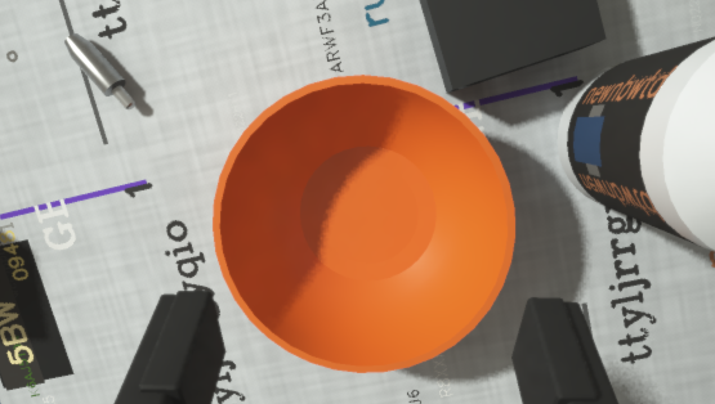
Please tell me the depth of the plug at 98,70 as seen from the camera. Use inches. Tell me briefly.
9.6 inches, roughly.
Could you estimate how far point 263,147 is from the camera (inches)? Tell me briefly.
Maybe 8.8 inches.
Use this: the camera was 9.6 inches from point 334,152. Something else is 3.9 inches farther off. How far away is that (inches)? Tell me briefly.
That would be 13.5 inches.
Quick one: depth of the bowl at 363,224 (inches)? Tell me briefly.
Depth: 9.8 inches.
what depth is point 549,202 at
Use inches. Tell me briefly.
The depth is 9.6 inches.
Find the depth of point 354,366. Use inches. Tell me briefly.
8.6 inches.
